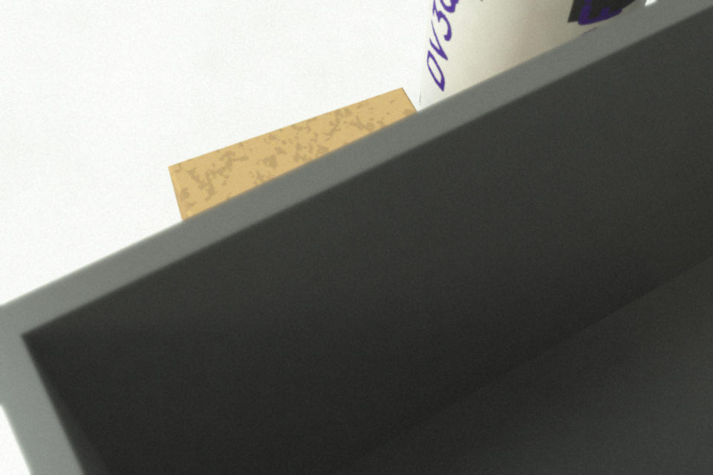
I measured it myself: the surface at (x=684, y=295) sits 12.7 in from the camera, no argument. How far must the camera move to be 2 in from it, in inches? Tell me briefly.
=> It works out to 10.7 in.
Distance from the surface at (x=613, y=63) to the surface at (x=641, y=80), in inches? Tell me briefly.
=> It comes to 0.6 in.
